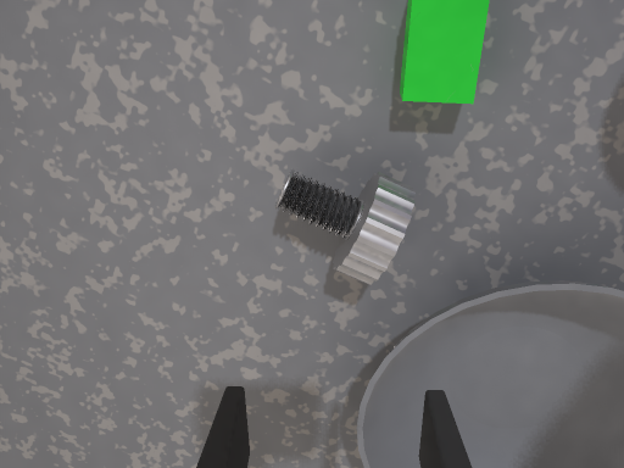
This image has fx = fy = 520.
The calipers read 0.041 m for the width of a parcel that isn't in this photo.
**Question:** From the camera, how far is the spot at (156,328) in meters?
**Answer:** 0.301

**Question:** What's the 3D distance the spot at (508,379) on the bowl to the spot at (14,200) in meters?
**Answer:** 0.282

